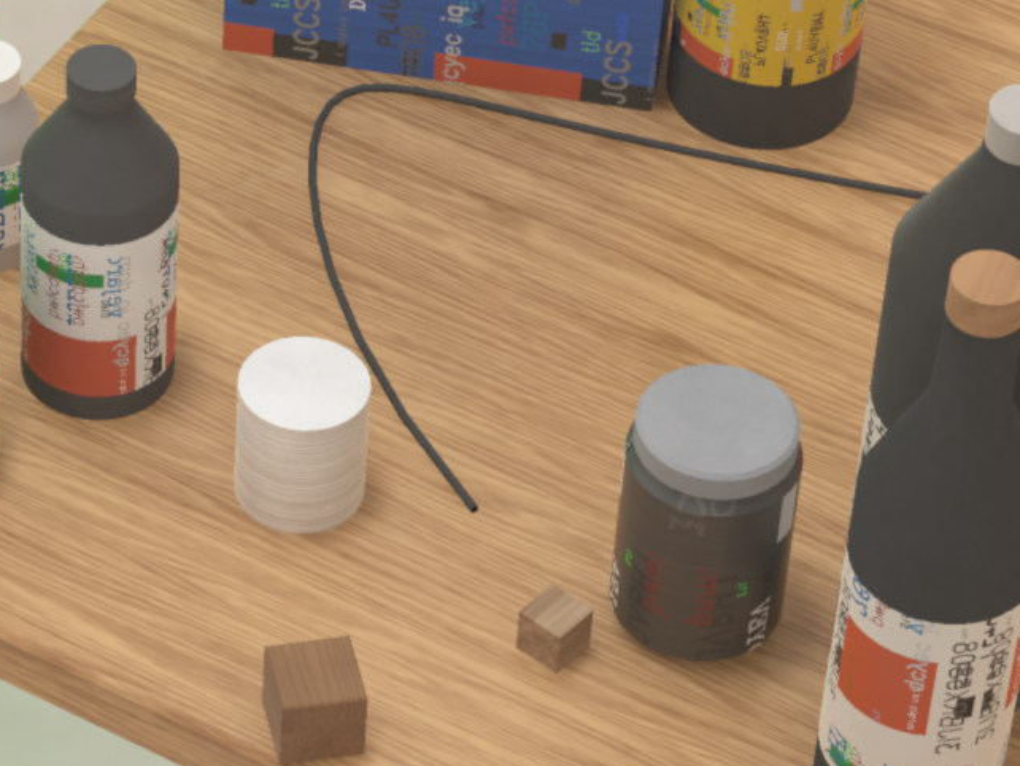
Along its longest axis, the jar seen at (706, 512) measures 0.4ft.
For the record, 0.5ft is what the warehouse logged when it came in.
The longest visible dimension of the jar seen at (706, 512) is 0.5ft.
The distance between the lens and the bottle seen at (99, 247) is 9.4ft.
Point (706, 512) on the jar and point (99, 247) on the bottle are 1.1ft apart.
